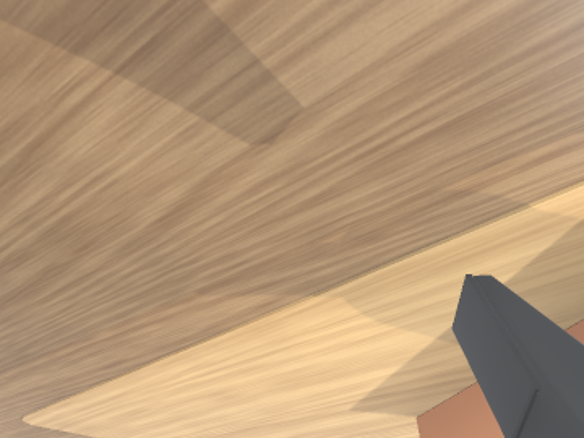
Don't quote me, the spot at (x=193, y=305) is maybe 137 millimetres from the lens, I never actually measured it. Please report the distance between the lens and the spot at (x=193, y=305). approx. 178 millimetres
